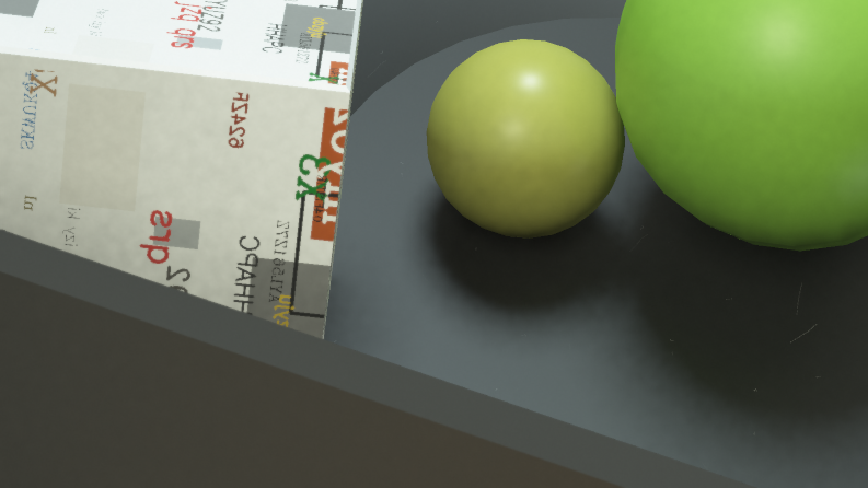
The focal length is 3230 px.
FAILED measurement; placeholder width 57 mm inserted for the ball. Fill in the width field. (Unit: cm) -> 3.9
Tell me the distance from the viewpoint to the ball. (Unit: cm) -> 62.9
